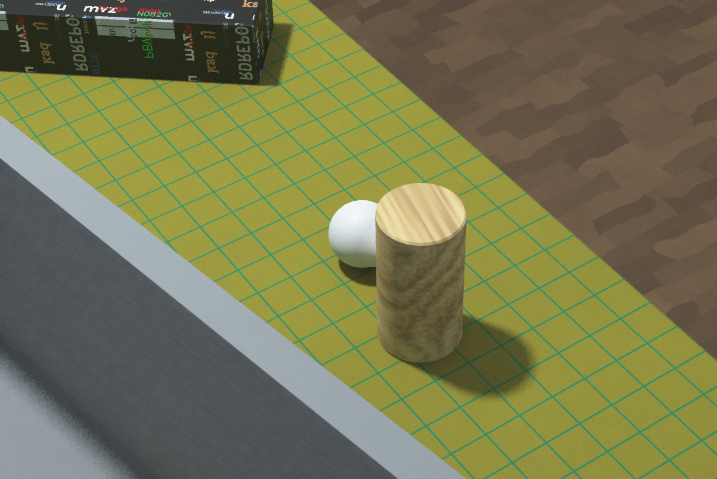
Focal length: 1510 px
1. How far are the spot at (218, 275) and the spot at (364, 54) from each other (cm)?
16.2
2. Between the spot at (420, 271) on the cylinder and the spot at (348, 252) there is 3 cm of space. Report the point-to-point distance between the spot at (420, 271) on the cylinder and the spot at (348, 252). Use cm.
3
